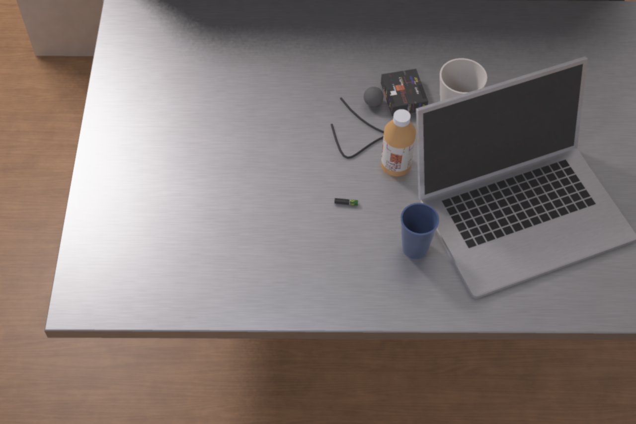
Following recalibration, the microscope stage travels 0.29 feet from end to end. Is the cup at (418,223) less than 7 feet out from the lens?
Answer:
yep
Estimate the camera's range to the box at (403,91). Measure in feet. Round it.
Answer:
6
